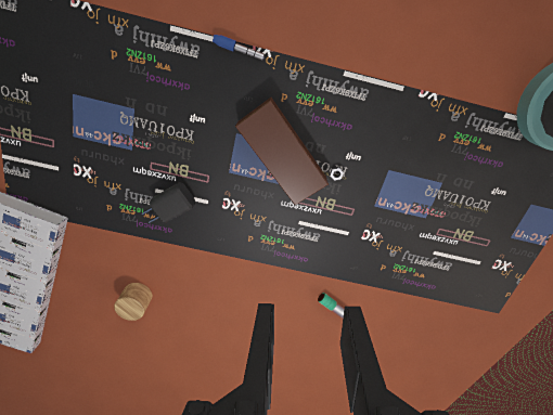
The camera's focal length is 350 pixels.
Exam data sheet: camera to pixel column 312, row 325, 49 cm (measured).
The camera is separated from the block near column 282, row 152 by 36 cm.
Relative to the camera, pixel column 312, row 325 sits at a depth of 49 cm.
